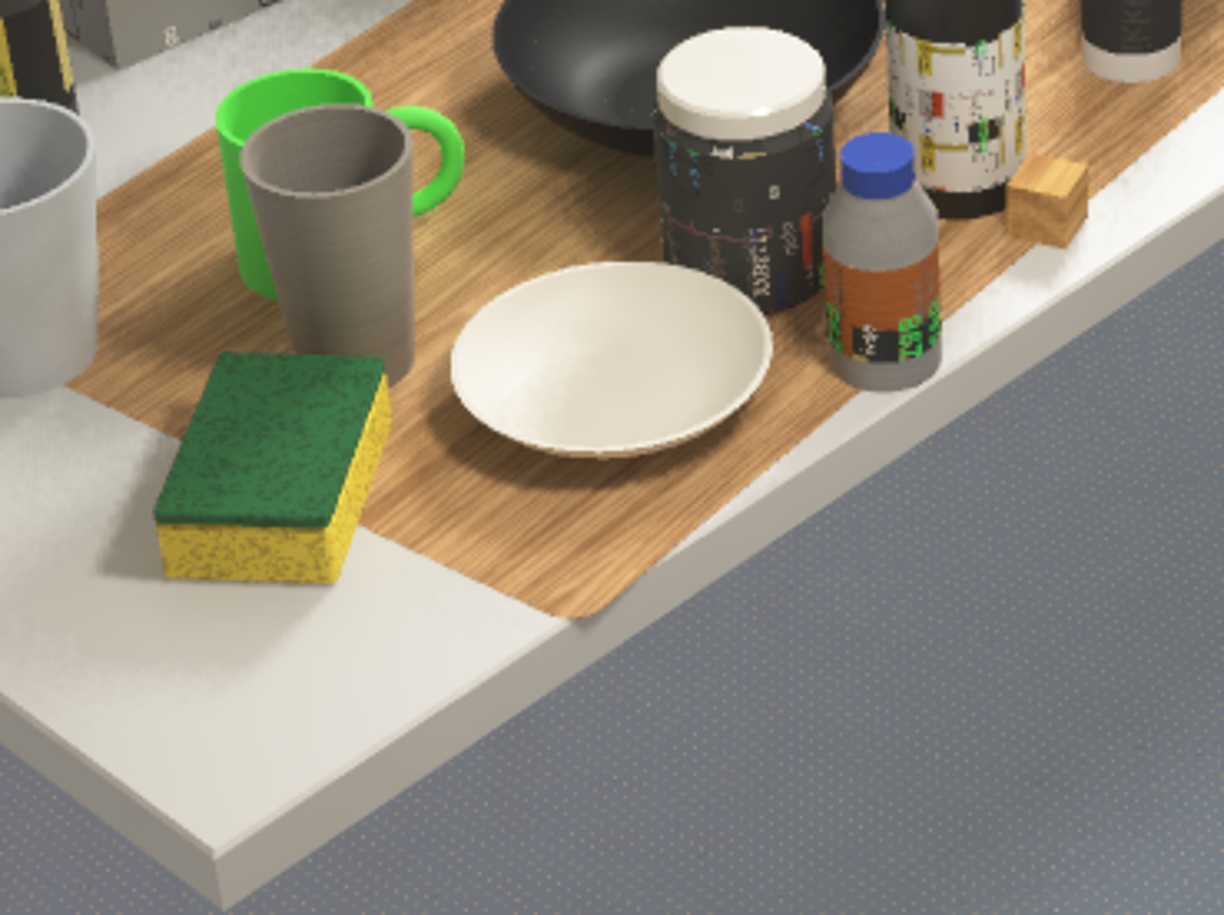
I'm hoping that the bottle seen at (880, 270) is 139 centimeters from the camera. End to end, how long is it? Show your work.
Distance from the camera ≈ 153.9 cm
Opposite edges: (876, 133), (886, 388)
Size in the image = √((886 - 876)² + (388 - 133)²) = 255 px
Focal length ≈ 3740 px
Real size = distance from the camera · size in the image / focal length = 153.9 · 255 / 3740 = 10.5 cm
